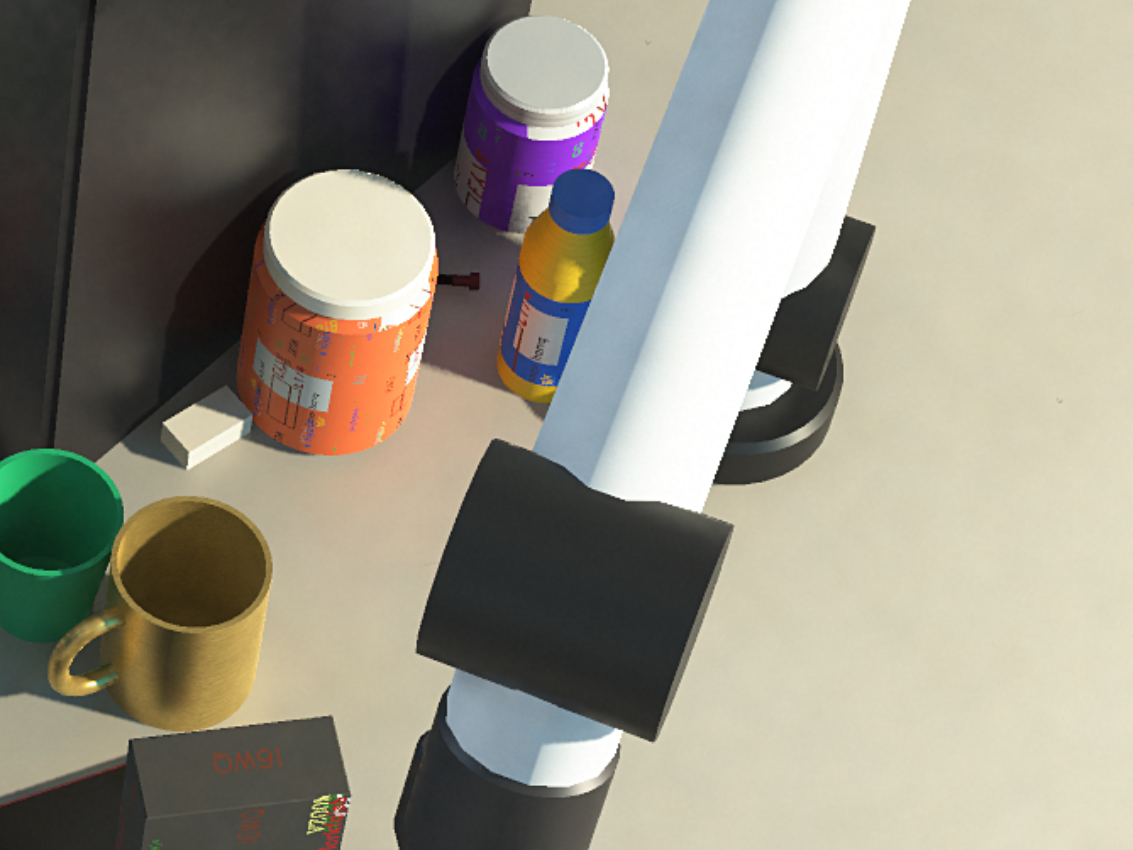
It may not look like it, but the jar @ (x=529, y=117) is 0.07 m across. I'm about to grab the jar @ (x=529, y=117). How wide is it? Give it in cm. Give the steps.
Actual size = 7.0 cm (your figure)
So the width is 7.0 cm.
